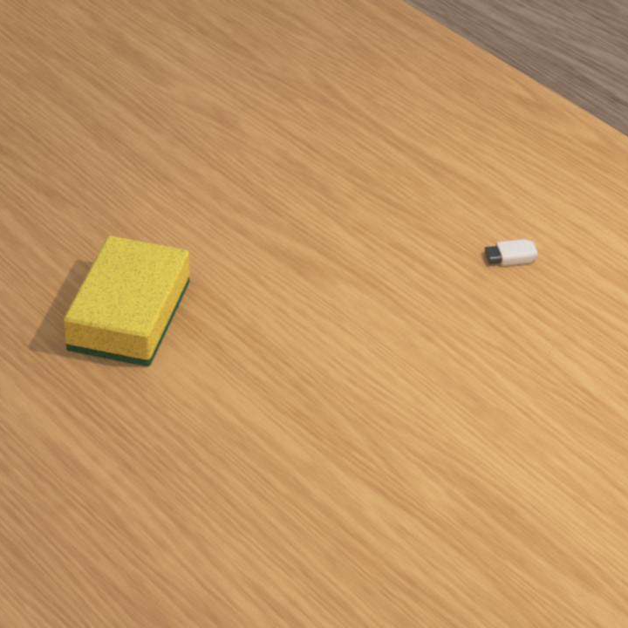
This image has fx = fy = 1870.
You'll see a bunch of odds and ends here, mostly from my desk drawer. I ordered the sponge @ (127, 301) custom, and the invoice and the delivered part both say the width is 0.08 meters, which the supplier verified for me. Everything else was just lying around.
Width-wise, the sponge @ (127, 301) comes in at 0.08 meters.
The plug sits 1.61 meters from the camera.
